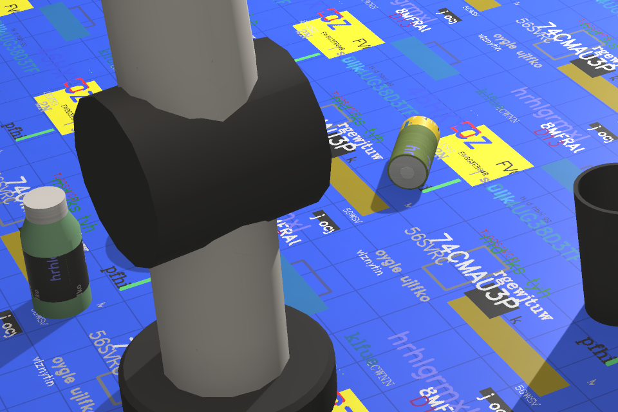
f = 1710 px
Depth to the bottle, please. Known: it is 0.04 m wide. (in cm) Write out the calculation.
Actual size = 4.0 cm (your figure)
Endpoints: (24, 257), (83, 247)
Apparent size = sqrt((83 - 24)^2 + (257 - 247)^2) = 60 px
Distance = focal length * actual size / apparent size = 1710 * 4.0 / 60 = 114.0 cm
